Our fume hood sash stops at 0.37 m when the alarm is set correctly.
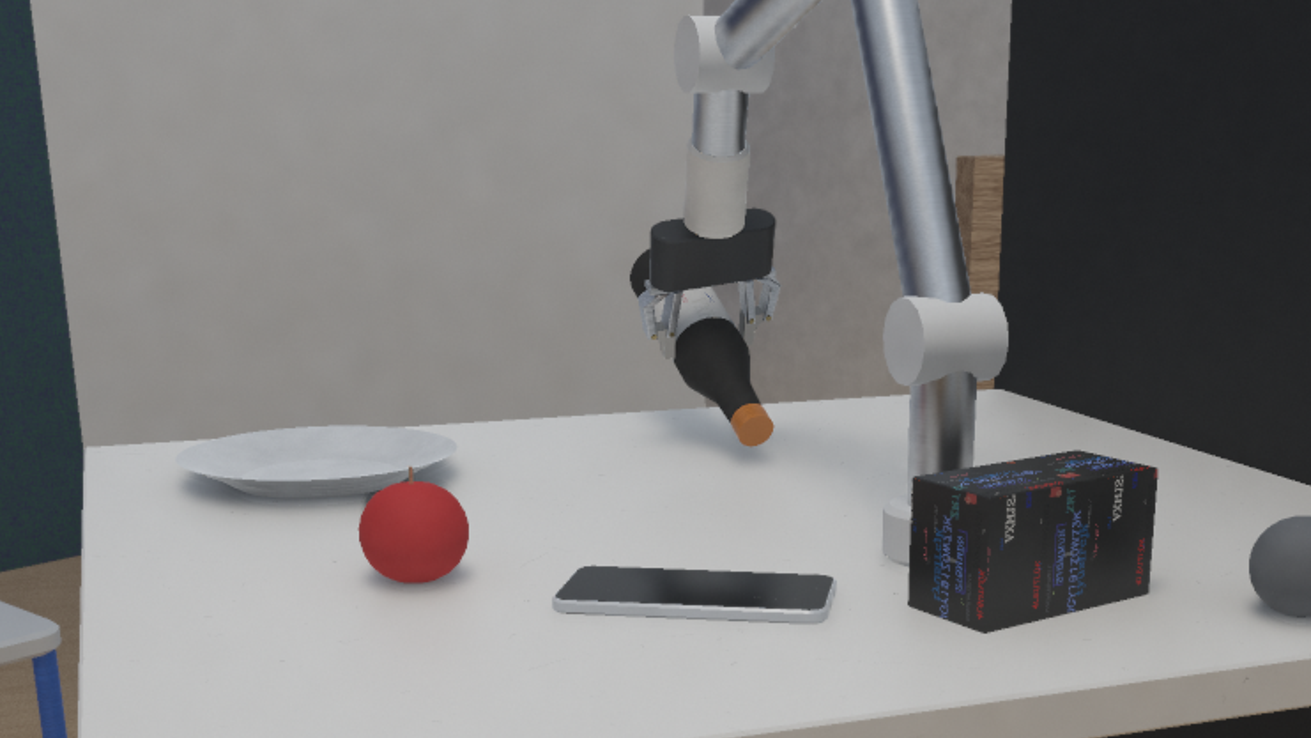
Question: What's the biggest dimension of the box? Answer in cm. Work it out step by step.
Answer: Distance ≈ 93.8 cm
Edge pixels: (910, 561), (1153, 521)
Size in the image = √((1153 − 910)² + (561 − 521)²) = 246 px
Focal length ≈ 1650 px
Actual size = distance × size in the image / focal length = 93.8 × 246 / 1650 = 14.0 cm
